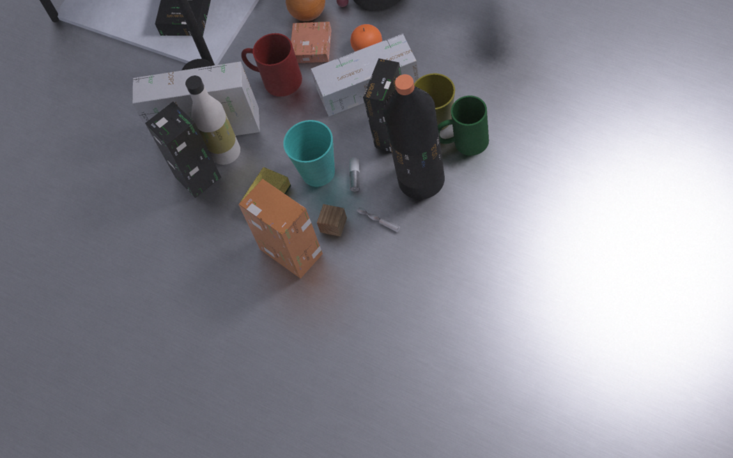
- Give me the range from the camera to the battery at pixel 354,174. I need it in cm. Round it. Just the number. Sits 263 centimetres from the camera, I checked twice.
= 263
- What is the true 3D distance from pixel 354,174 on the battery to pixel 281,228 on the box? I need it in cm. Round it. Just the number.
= 33
